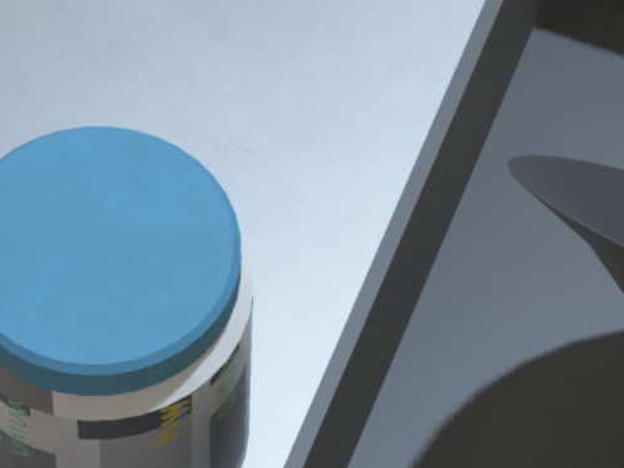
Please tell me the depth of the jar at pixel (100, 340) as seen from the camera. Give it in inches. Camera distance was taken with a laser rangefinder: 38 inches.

38 inches.

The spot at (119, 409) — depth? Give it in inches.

Depth: 38.4 inches.

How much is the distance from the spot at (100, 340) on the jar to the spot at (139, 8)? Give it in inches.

8.1 inches

